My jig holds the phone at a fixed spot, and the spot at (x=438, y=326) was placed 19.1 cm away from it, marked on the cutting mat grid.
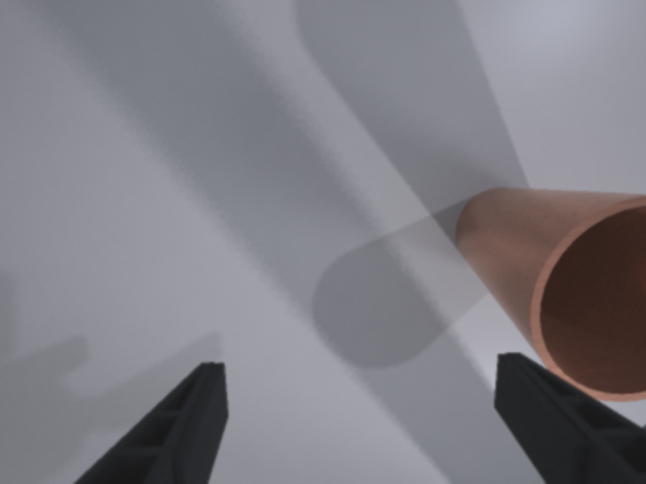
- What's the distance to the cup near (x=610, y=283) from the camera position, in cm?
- Seen from the camera, the cup near (x=610, y=283) lies at a depth of 13.9 cm.
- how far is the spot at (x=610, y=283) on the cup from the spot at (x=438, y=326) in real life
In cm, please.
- The straight-line distance between the spot at (x=610, y=283) on the cup and the spot at (x=438, y=326) is 7 cm.
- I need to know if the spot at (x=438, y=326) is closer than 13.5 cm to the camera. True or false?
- False
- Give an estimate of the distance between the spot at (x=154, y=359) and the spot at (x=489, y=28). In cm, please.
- A straight line from the spot at (x=154, y=359) to the spot at (x=489, y=28) would be 19 cm long.
